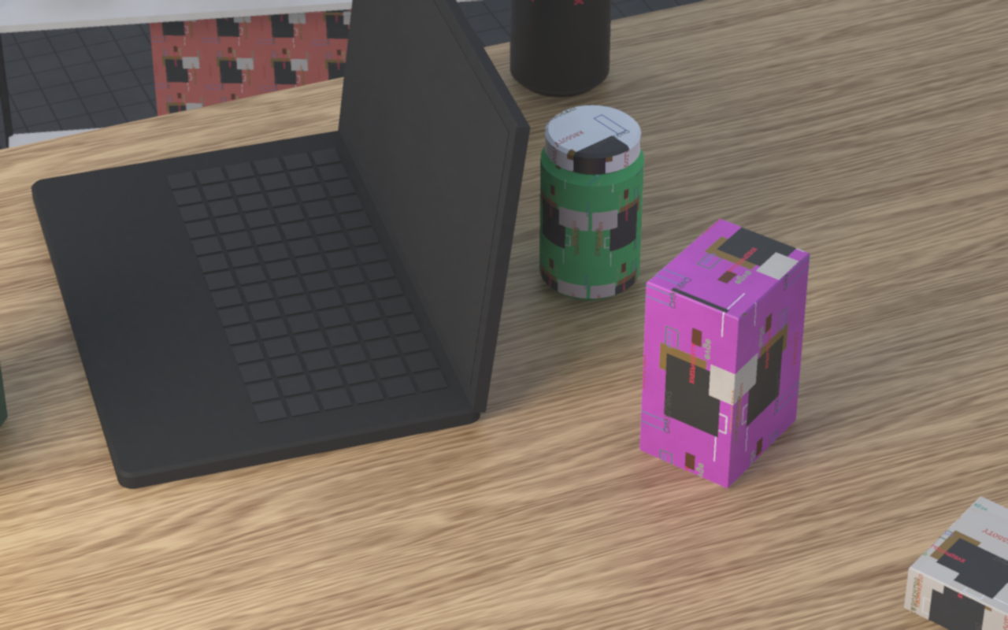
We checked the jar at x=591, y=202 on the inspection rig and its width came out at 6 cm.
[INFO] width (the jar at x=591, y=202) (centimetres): 6
